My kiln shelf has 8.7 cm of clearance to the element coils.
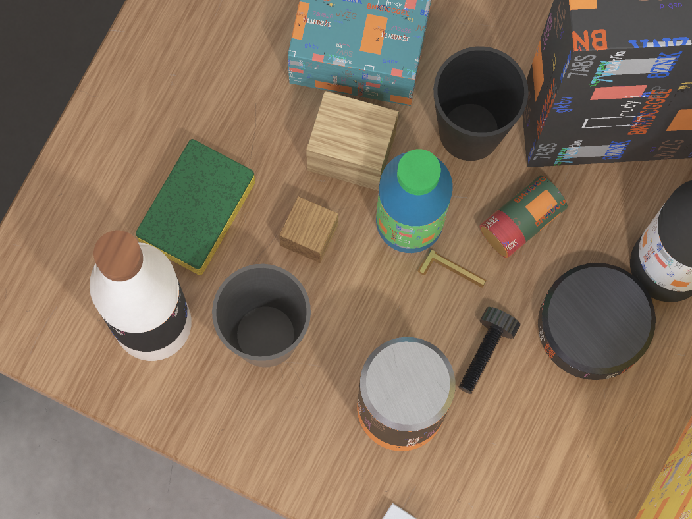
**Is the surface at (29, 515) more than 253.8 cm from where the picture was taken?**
No

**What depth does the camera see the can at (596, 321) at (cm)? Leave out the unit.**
129.6

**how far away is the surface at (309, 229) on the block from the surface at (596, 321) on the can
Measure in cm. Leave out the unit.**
22.6

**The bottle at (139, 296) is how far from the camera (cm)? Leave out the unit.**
115.8

